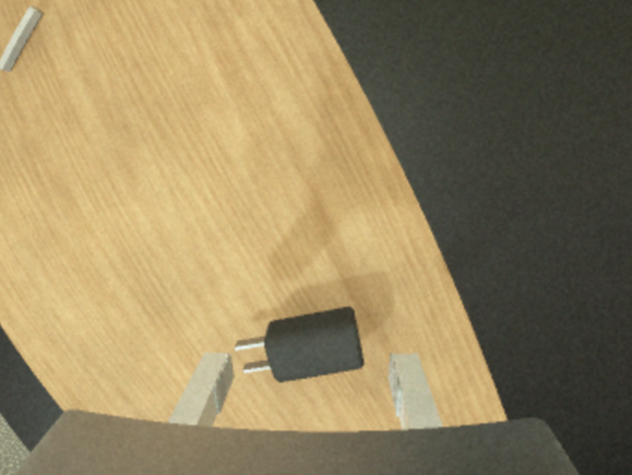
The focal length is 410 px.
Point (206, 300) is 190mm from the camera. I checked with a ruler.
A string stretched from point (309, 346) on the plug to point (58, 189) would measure 144mm.
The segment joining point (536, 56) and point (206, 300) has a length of 193mm.
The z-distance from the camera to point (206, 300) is 190mm.
